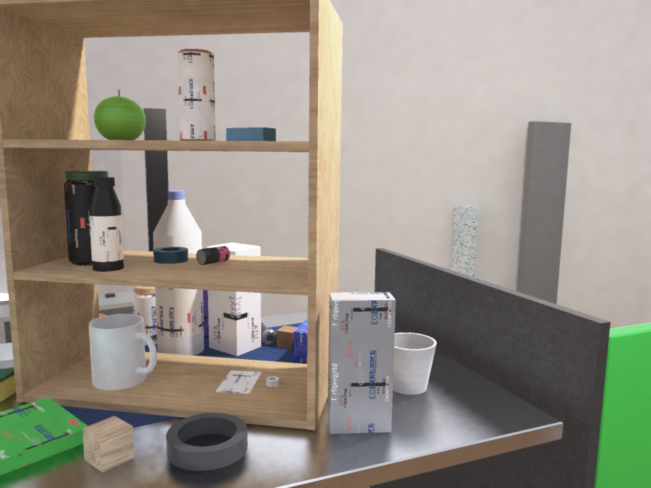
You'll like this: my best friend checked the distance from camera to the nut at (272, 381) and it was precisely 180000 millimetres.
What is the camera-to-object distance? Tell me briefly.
That 180000 millimetres doesn't fit this picture. I'd estimate 864 millimetres.
